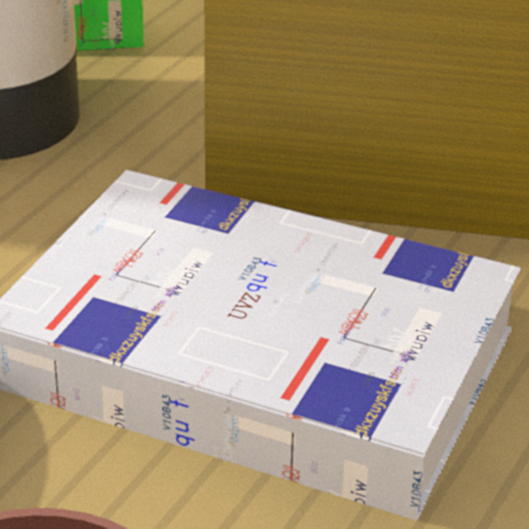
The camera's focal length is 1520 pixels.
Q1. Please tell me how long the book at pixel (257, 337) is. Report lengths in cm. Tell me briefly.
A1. Probably 18.7 cm.

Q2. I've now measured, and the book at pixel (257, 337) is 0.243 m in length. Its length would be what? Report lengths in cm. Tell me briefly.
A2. 24.3 cm end to end.

